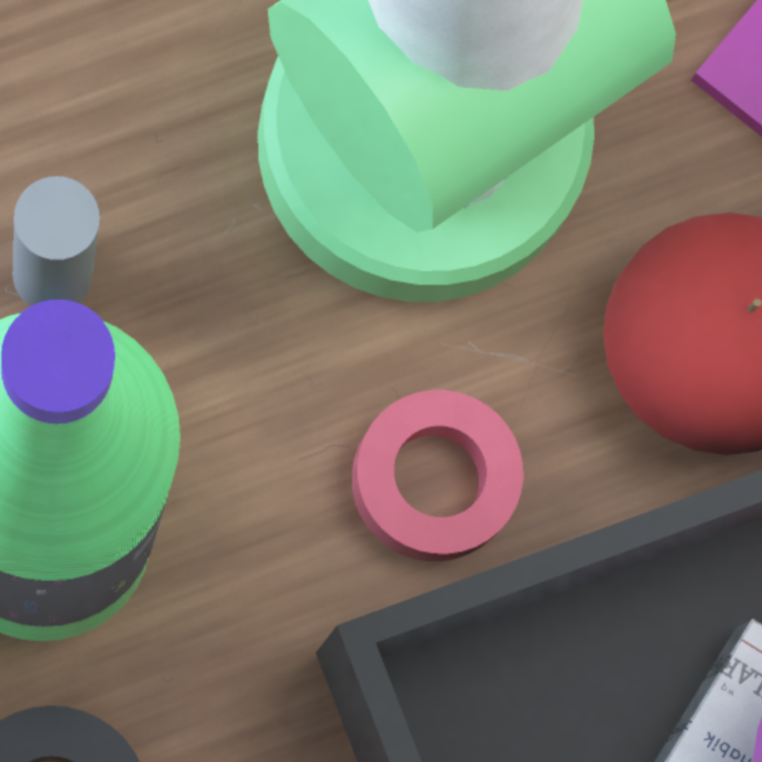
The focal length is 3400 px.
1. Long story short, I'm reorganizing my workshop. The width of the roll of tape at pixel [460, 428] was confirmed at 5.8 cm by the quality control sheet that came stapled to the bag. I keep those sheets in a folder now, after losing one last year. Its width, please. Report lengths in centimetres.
5.8 cm
